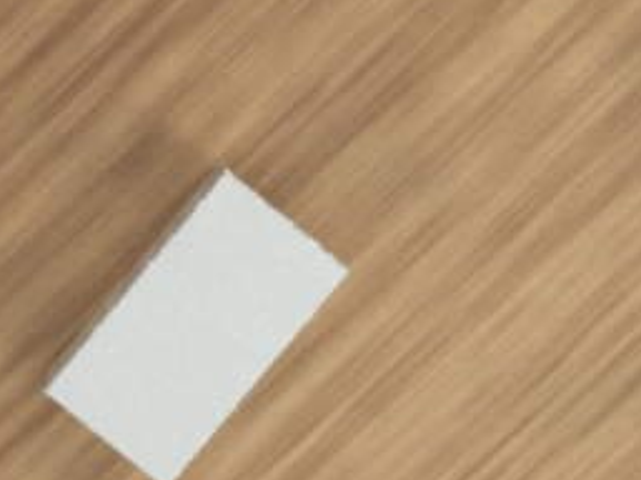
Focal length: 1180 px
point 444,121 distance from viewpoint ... 38.2 cm
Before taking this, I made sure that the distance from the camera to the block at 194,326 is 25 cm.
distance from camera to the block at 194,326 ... 25 cm
